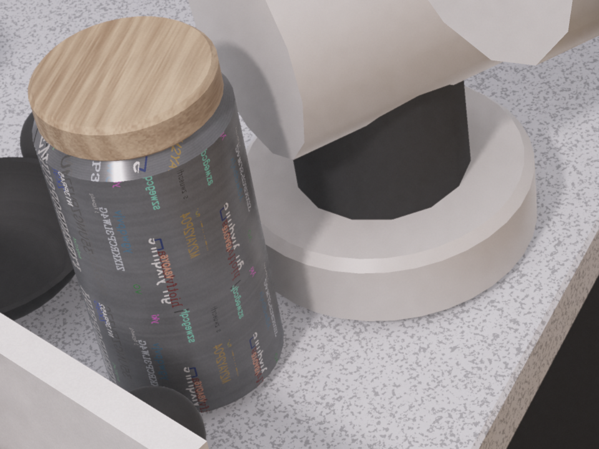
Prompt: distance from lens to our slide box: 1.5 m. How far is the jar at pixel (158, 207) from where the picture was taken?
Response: 0.552 m or so.

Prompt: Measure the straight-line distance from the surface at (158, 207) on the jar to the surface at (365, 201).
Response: I get 0.117 m.

